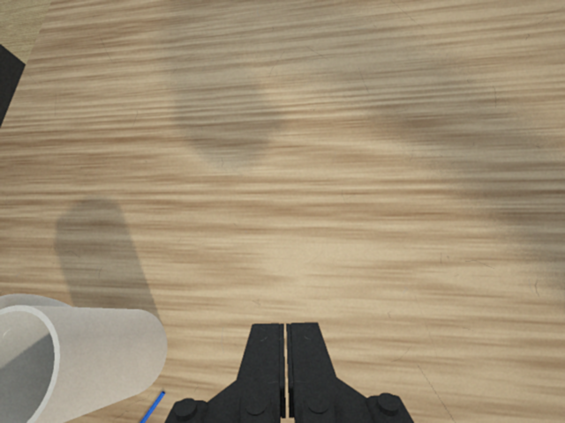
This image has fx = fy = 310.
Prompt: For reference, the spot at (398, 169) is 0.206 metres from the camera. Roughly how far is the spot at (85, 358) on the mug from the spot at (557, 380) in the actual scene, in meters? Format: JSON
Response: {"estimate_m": 0.227}

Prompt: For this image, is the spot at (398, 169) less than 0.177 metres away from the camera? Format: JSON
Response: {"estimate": false}

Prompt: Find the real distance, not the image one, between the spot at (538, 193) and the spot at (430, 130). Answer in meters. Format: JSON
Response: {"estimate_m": 0.074}

